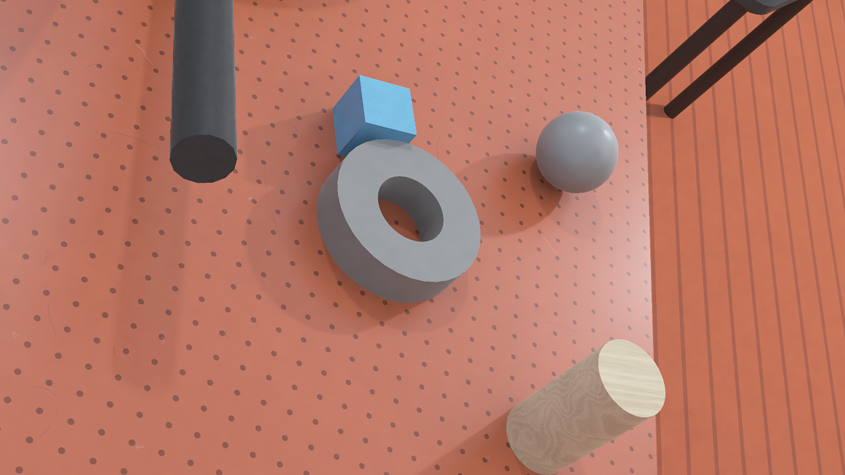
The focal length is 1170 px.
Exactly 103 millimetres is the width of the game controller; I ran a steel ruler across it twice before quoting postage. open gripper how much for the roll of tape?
about 67 millimetres
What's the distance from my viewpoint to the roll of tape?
about 472 millimetres
